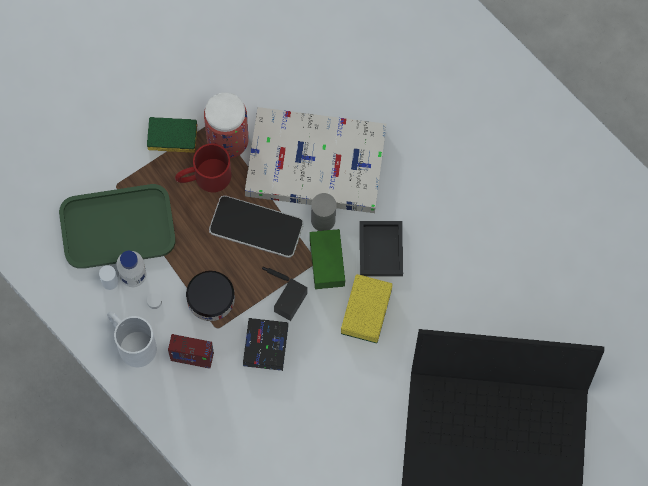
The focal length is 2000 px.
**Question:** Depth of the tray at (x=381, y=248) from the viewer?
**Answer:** 3.6 m

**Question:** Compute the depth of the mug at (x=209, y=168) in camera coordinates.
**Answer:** 3.6 m

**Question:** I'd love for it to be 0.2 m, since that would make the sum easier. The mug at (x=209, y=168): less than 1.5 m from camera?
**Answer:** no

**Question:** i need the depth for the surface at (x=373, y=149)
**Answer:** 3.6 m

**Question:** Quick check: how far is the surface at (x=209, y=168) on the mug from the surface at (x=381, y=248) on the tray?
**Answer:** 0.3 m

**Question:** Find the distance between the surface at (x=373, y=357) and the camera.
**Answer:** 3.5 m

